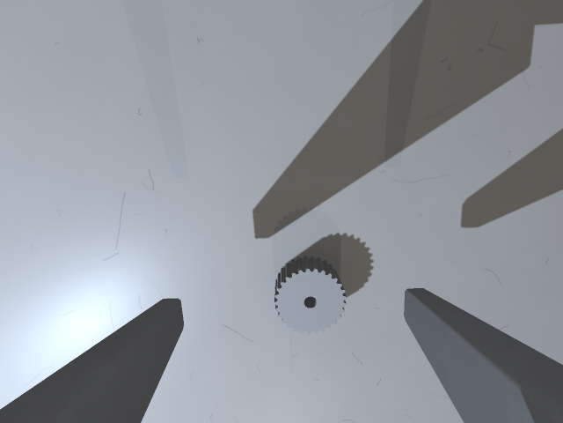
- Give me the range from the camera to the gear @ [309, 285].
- 140 millimetres.
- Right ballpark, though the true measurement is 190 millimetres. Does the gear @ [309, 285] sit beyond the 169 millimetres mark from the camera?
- Yep.
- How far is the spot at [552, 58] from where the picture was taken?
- 180 millimetres.
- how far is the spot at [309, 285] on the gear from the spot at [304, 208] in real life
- 50 millimetres.
